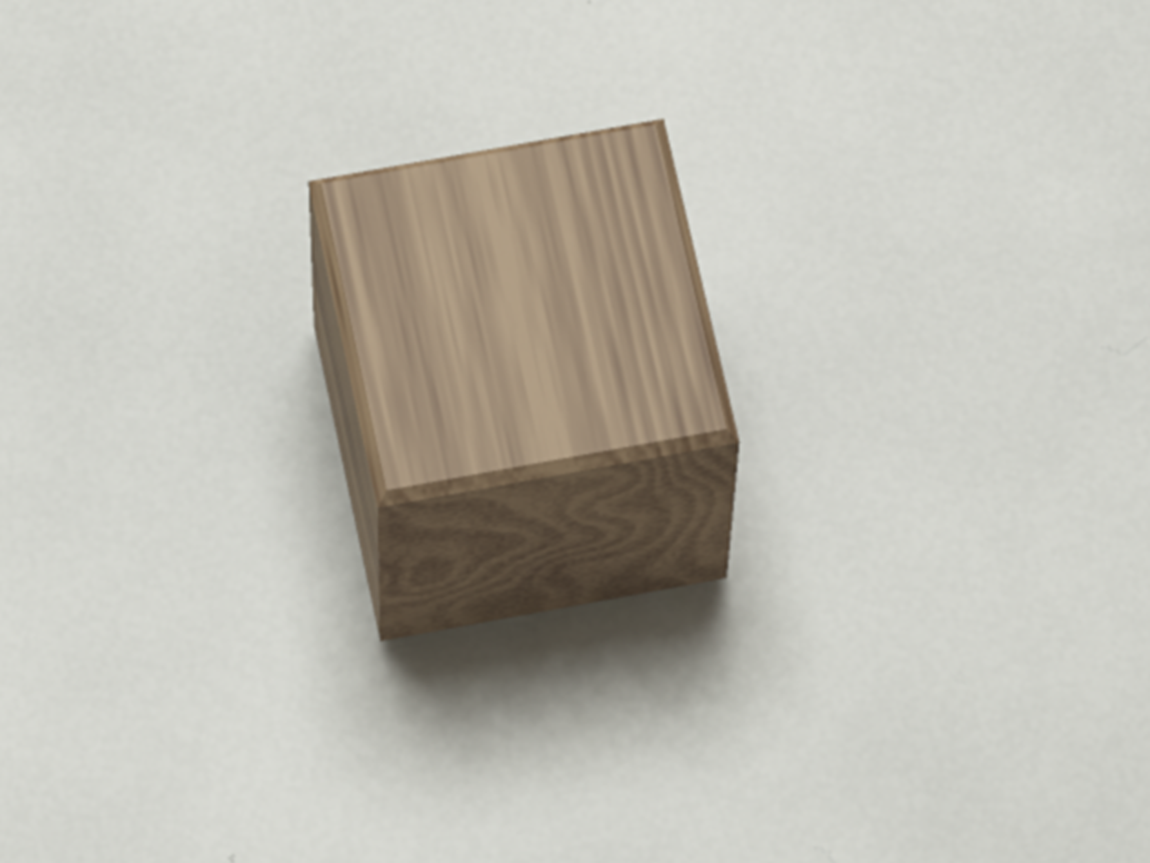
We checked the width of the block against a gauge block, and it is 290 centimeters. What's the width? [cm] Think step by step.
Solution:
290 centimeters can't be right, so I'll go by the picture.
Depth ~ 58.6 cm
Opposite edges: (333, 413), (715, 343)
Apparent span = sqrt((715 - 333)**2 + (413 - 343)**2) = 388 px
Focal length ~ 7250 px
Real span = depth * apparent span / focal length = 58.6 * 388 / 7250 = 3.1 cm
